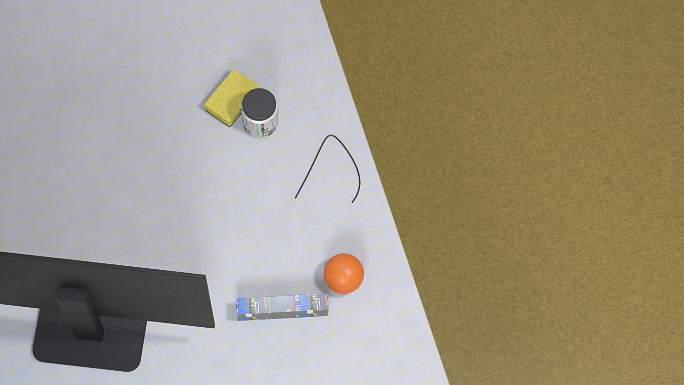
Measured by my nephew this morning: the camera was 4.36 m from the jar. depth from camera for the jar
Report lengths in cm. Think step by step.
Distance = 436.0 cm, as given
No estimate is needed, so the answer is 436.0 cm.
